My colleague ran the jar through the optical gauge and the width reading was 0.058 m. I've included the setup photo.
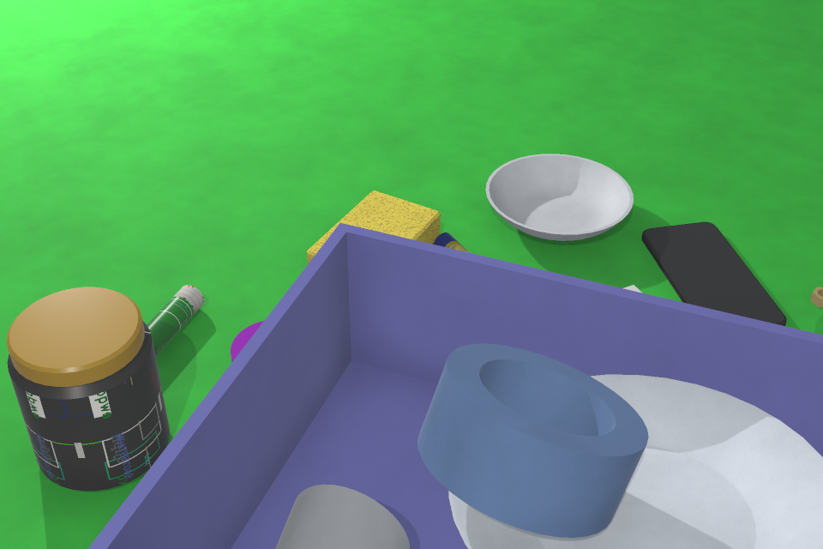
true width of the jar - 0.058 m
